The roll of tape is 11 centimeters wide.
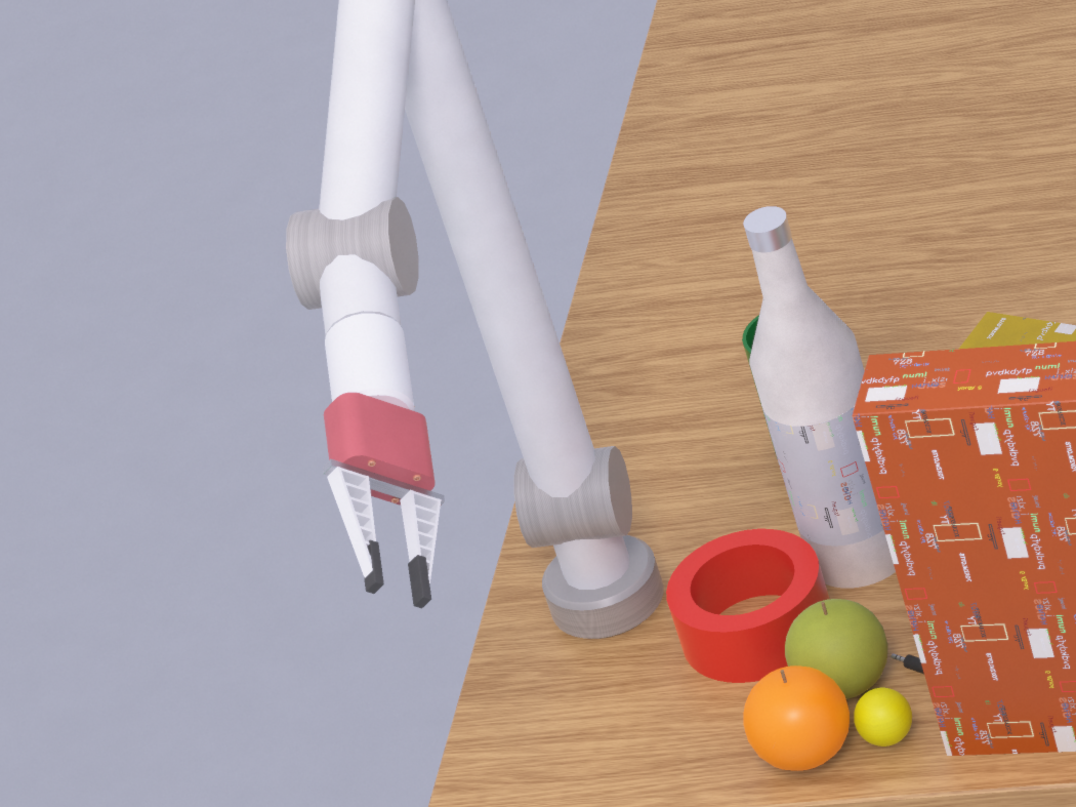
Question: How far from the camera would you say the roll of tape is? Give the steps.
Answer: True size ≈ 11.0 cm, as given
Edge pixels: (677, 628), (824, 581)
Apparent size = √((824 − 677)² + (628 − 581)²) = 154 px
Focal length ≈ 4360 px
Distance = focal length × true size / apparent size = 4360 × 11.0 / 154 = 311.4 cm
